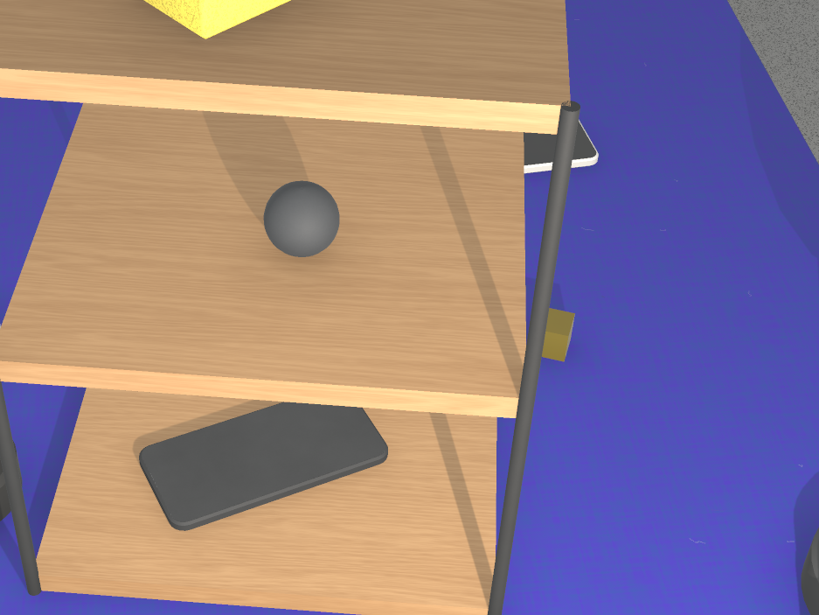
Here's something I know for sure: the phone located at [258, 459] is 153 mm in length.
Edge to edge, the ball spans 42 mm.
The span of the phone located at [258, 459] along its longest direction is 153 mm.
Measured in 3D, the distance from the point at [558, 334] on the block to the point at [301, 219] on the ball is 306 mm.
